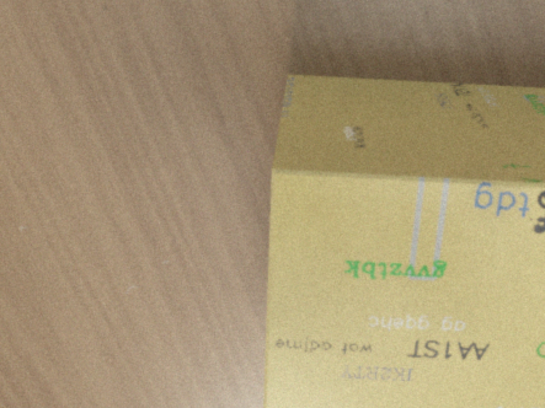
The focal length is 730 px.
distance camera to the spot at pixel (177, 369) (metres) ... 0.295
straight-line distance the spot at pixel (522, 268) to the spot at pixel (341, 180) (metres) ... 0.048
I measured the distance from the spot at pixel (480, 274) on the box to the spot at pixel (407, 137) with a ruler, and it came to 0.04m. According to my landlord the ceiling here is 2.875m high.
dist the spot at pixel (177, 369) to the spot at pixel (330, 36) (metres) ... 0.144
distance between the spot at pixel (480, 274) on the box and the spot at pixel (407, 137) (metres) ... 0.04
